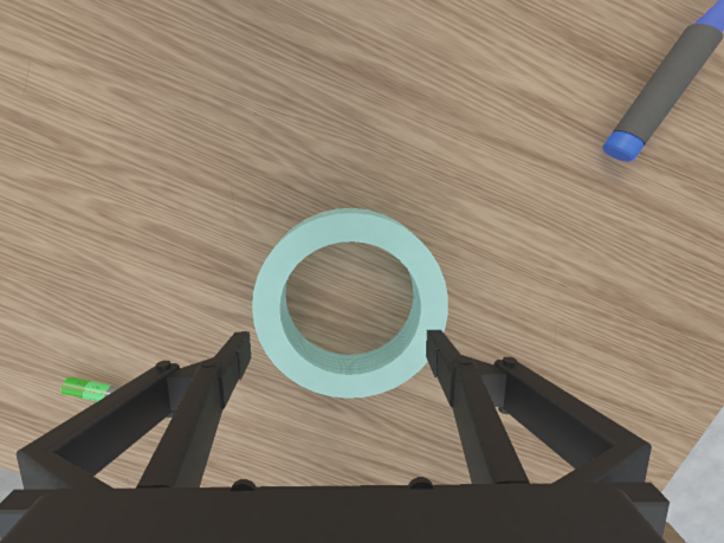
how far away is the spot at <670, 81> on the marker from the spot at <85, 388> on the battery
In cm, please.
approximately 35.9 cm
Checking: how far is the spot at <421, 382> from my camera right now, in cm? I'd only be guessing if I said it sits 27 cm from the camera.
approximately 25.8 cm
